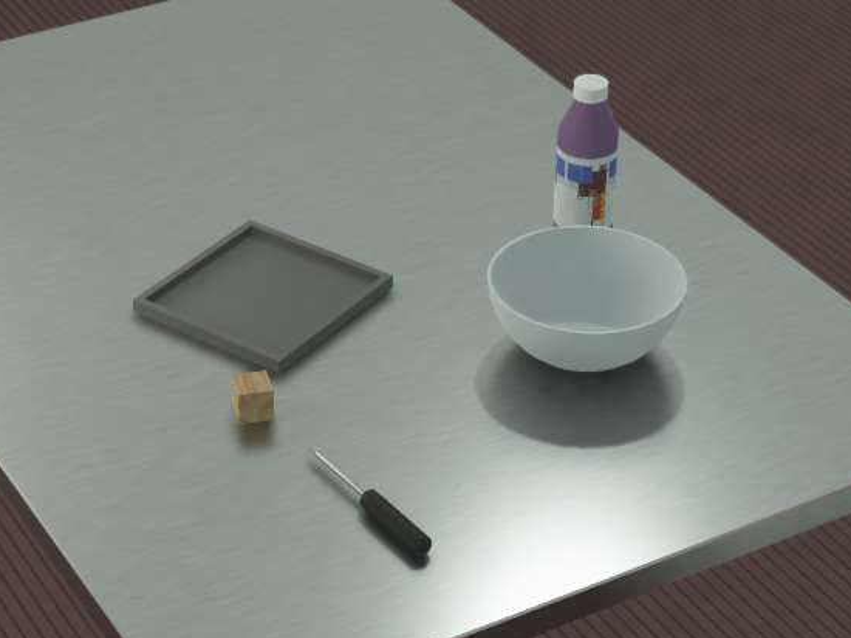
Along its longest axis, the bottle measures 0.14m.
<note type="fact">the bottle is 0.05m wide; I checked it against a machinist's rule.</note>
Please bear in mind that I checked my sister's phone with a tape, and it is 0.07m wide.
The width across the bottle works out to 0.05m.
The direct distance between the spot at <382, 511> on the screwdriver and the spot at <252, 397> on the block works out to 0.17m.
